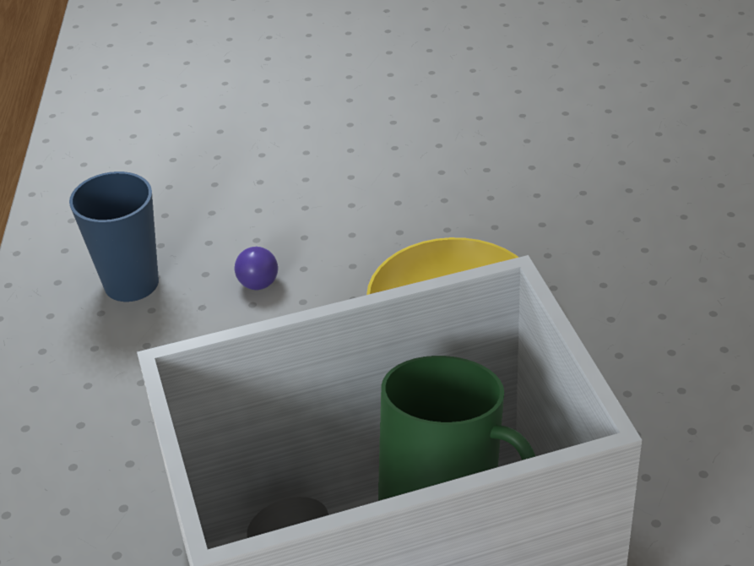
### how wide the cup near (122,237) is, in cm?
6.7

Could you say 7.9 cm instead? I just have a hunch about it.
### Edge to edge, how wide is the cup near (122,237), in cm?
6.7

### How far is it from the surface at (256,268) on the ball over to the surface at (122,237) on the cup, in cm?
13

